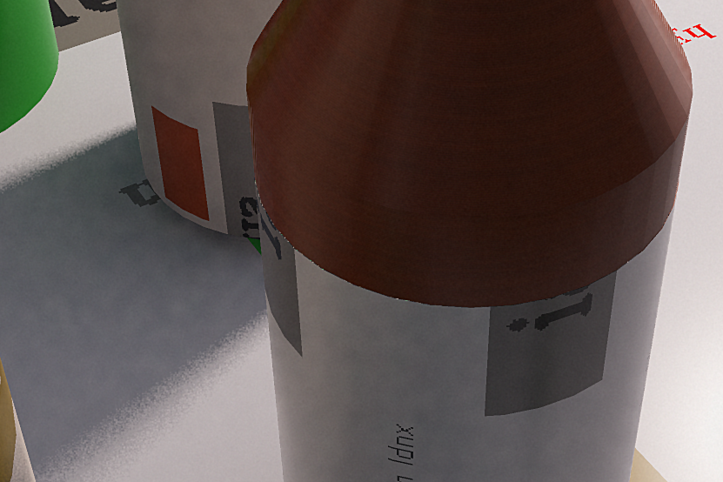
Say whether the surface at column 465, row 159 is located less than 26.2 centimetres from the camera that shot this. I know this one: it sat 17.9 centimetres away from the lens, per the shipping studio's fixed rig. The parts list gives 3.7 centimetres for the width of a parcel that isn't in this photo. yep
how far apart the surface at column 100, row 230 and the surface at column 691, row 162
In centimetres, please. 14.5 centimetres
